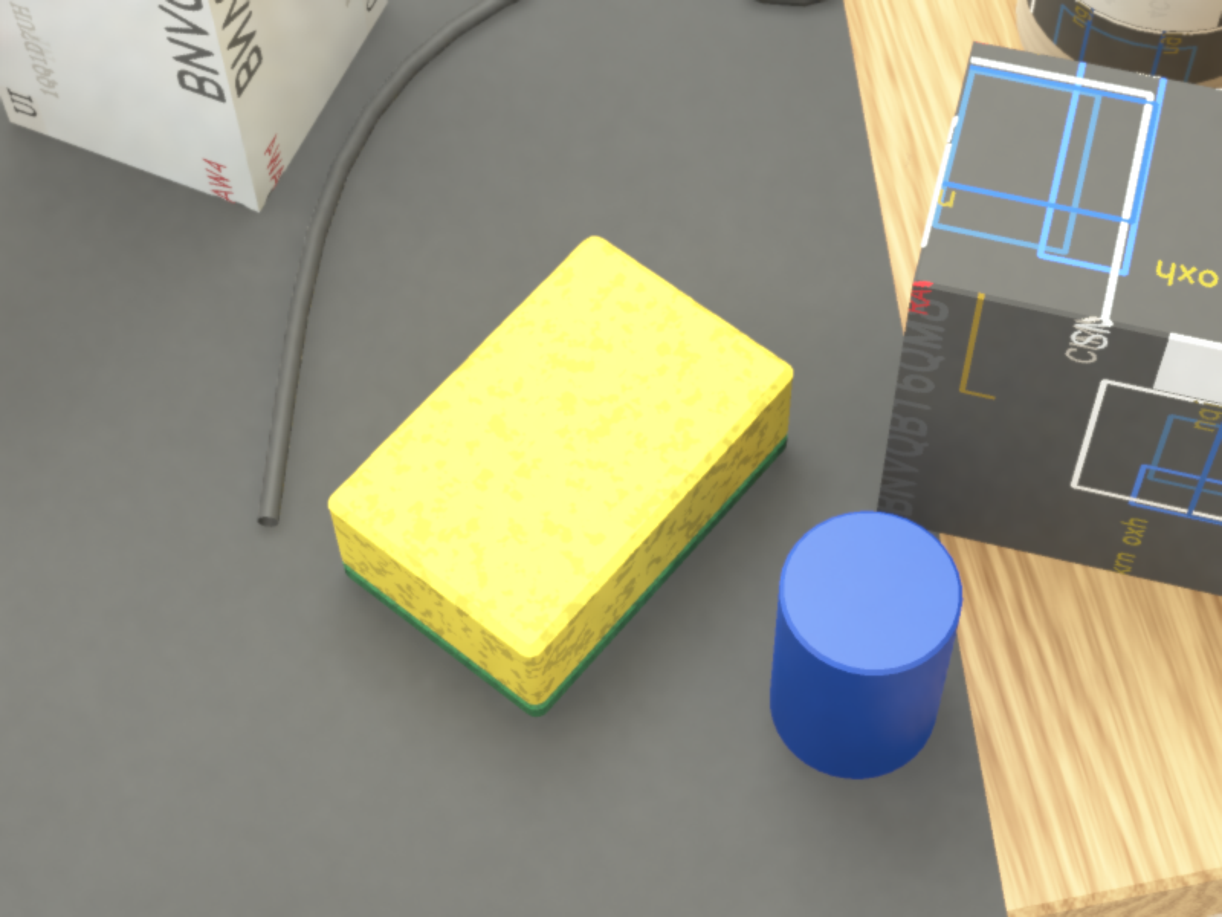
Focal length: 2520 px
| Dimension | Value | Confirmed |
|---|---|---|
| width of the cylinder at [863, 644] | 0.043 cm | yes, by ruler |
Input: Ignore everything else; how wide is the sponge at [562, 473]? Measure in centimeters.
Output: About 6.7 cm
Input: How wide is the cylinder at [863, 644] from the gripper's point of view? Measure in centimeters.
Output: That 0.043 cm doesn't fit this picture. I'd estimate 3.6 cm.
